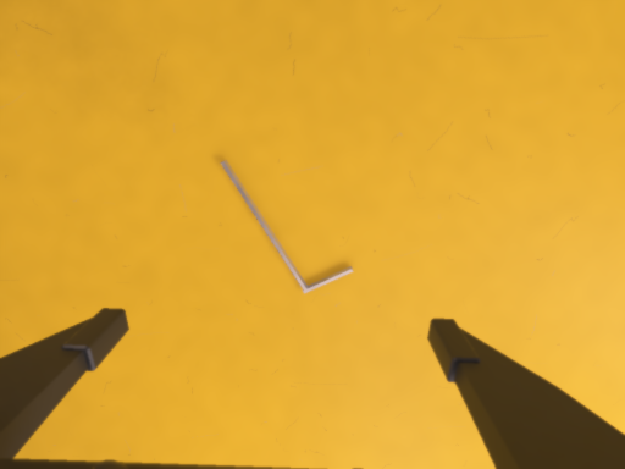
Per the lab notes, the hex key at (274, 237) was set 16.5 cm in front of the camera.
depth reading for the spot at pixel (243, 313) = 18.8 cm
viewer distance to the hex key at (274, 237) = 16.5 cm
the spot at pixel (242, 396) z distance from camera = 21.4 cm
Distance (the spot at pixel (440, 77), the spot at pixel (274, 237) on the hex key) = 10.4 cm
